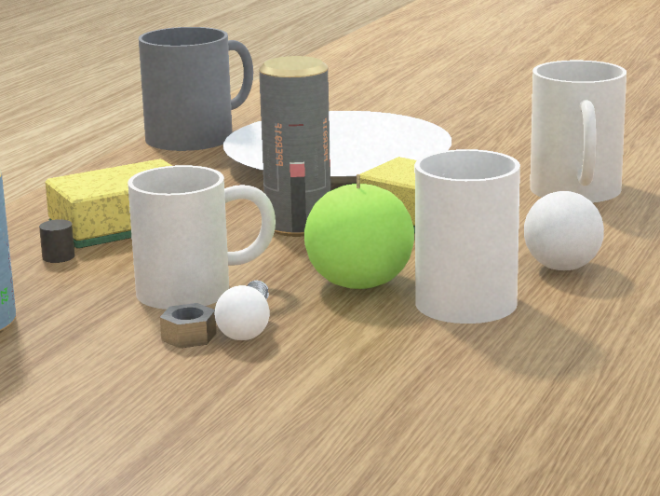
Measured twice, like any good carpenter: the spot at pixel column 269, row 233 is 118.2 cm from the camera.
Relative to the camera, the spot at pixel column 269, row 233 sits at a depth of 118.2 cm.
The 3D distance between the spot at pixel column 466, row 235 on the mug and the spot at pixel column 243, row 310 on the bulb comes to 17.4 cm.
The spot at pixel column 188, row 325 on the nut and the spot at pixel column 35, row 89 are 425.9 cm apart.
